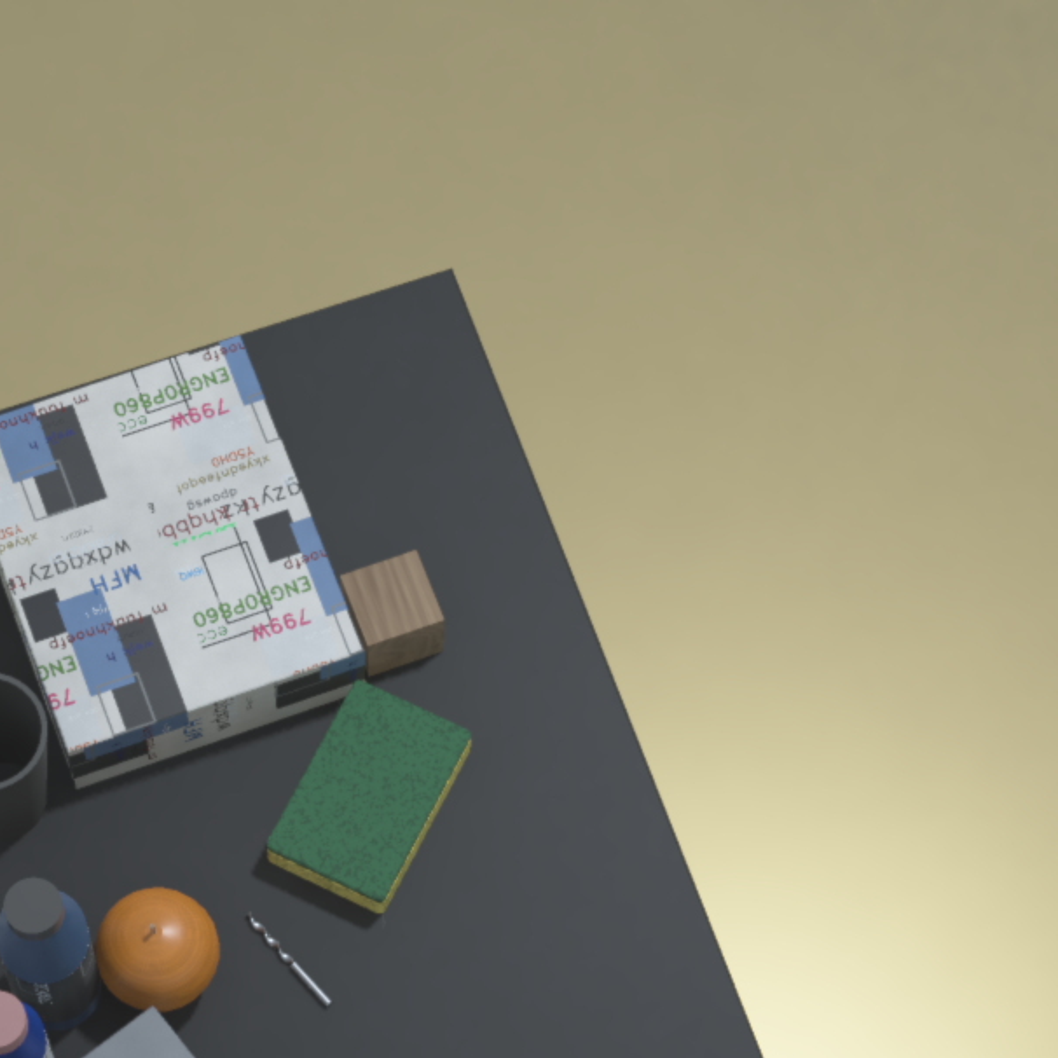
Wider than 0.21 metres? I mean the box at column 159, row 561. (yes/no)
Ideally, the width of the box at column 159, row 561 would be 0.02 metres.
No
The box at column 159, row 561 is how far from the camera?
2.06 metres
